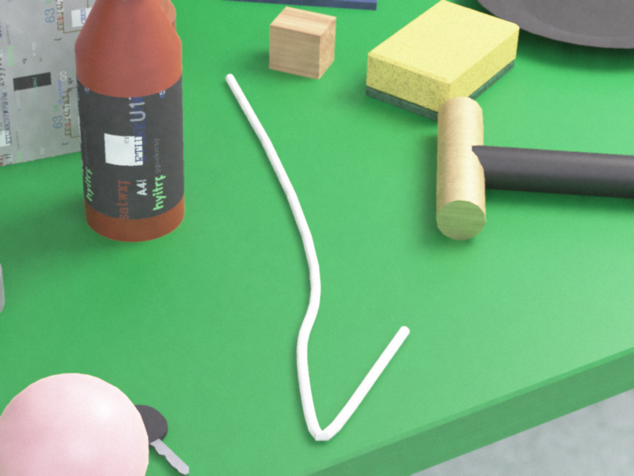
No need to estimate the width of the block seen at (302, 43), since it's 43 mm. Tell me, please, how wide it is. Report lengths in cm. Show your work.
Actual span ~ 4.3 cm, as given
So the width is 4.3 cm.
